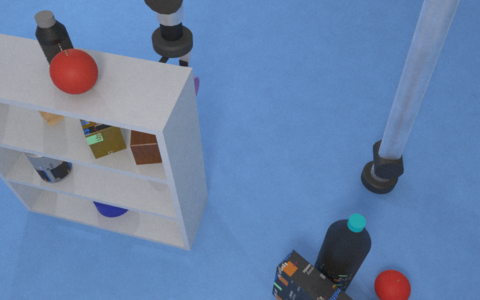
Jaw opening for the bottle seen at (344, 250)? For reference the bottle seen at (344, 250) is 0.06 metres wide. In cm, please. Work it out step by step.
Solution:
Physical size = 6.0 cm (from the question)
So the width is 6.0 cm.
